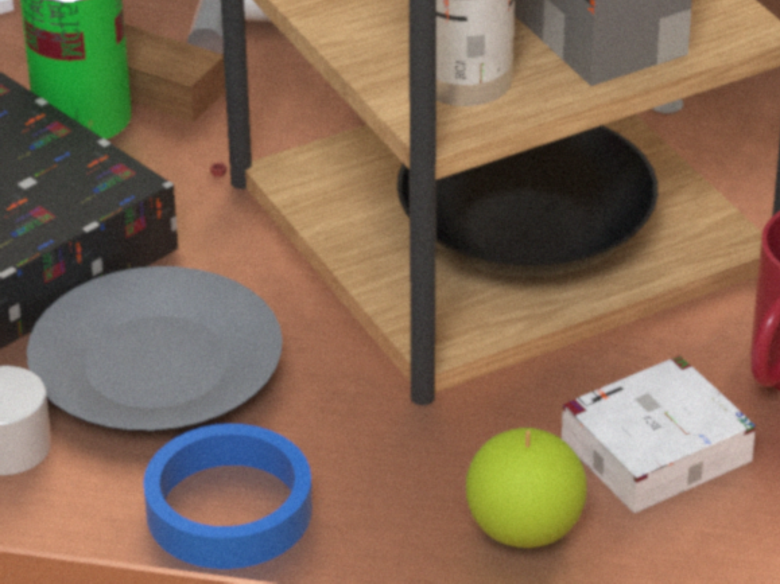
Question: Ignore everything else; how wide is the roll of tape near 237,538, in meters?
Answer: 0.09 m.

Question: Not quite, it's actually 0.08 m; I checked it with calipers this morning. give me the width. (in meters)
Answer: 0.08 m.

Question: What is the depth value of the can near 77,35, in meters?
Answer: 1.55 m.

